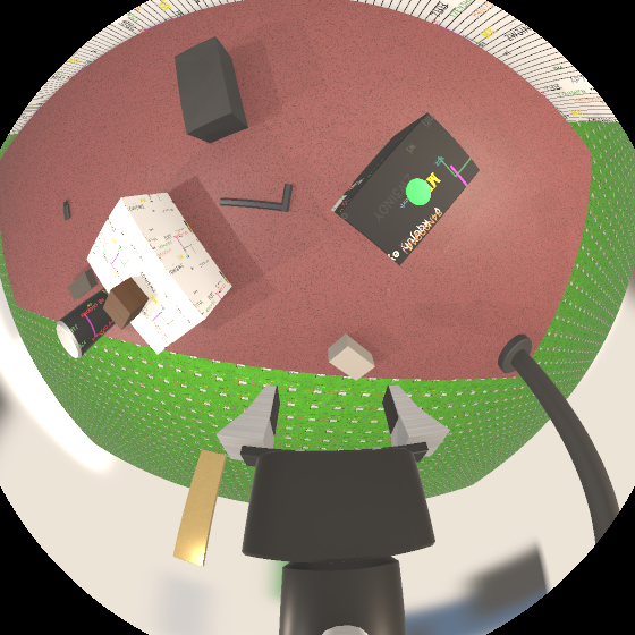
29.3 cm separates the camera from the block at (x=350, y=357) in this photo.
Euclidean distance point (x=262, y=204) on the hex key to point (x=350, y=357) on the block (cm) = 21.8
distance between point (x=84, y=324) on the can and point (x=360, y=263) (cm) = 39.5
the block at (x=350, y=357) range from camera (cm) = 29.3
